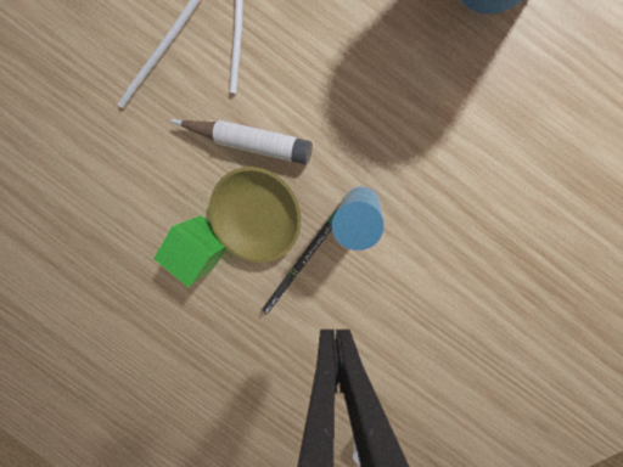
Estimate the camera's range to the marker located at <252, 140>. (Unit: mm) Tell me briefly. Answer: Estimated at 205 mm.
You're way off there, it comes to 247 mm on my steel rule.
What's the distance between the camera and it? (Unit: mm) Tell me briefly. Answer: Depth: 247 mm.
